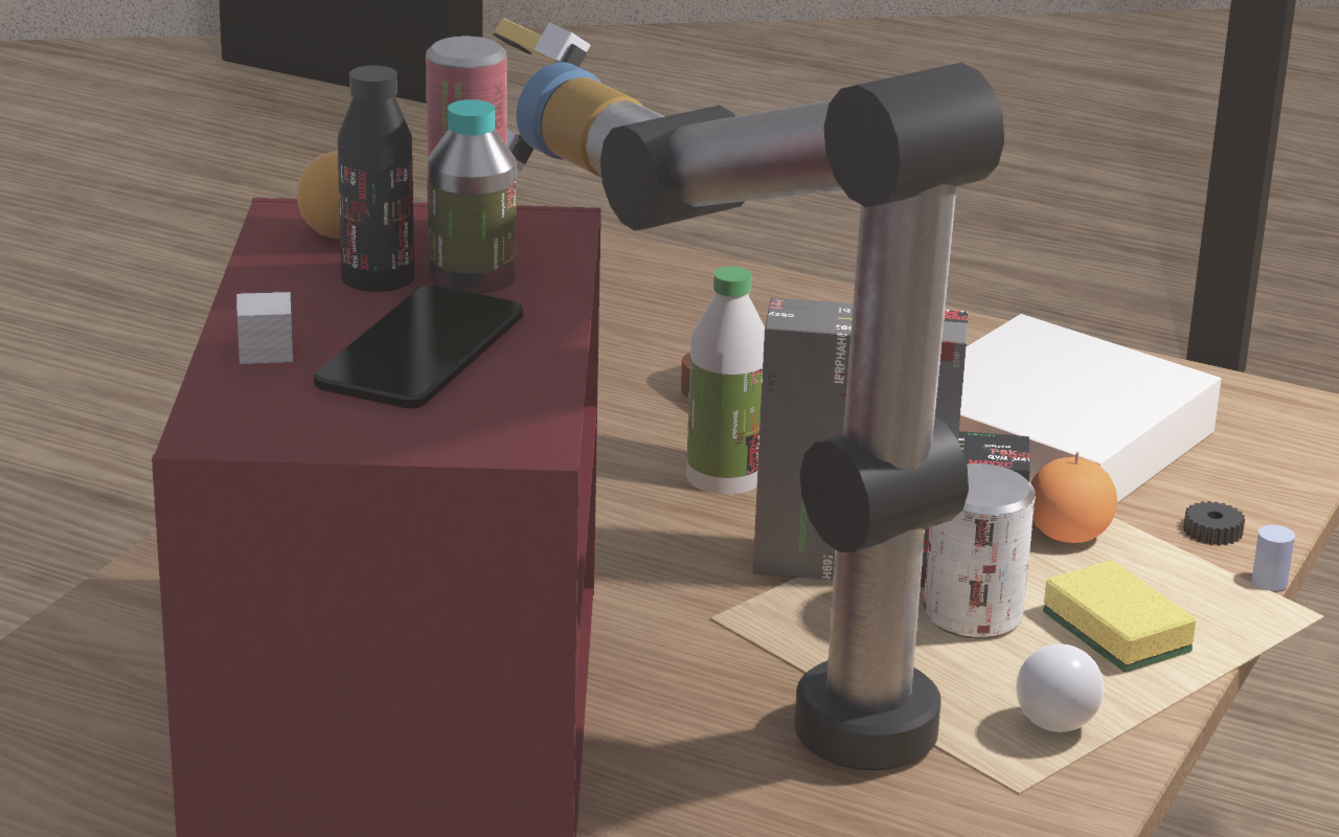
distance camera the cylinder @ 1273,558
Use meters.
roughly 2.06 m
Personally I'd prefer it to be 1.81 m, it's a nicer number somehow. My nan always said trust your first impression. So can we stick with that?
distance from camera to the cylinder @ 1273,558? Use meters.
roughly 2.06 m
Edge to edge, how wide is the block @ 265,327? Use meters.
roughly 0.03 m
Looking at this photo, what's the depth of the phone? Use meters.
roughly 1.68 m
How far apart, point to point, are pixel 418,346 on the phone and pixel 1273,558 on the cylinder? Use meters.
roughly 0.73 m
